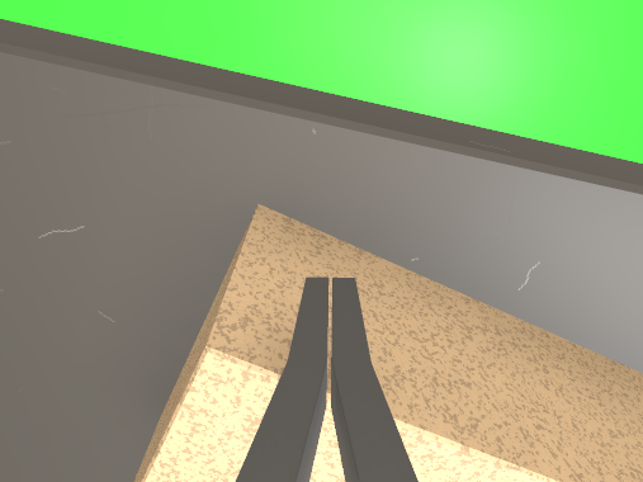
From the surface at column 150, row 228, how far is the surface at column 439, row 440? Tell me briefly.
Roughly 4.4 inches in a straight line.
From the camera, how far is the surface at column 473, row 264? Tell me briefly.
Around 6.8 inches.
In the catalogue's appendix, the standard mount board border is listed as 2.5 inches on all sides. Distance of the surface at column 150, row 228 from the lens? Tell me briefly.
6.8 inches.
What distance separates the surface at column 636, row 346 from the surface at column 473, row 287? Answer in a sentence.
I get 2.6 inches.
